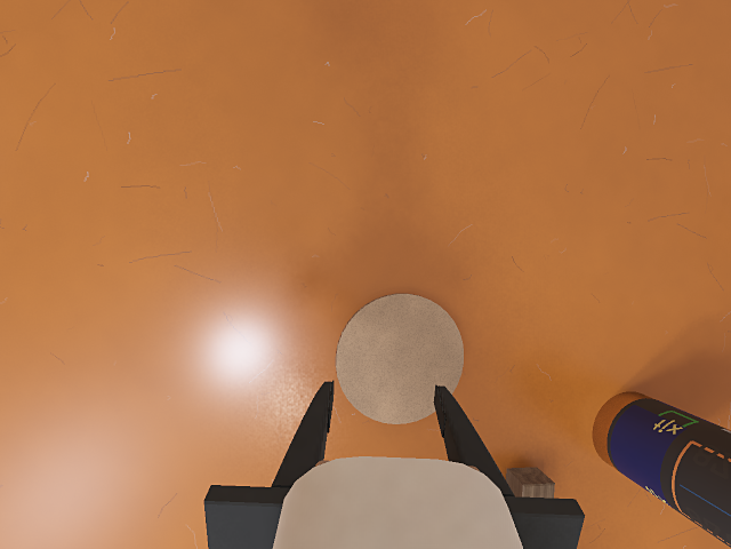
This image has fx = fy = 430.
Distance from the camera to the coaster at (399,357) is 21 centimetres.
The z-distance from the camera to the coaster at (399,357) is 21 centimetres.
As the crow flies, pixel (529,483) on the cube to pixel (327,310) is 13 centimetres.
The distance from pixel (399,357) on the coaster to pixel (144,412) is 12 centimetres.
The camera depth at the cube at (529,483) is 21 centimetres.
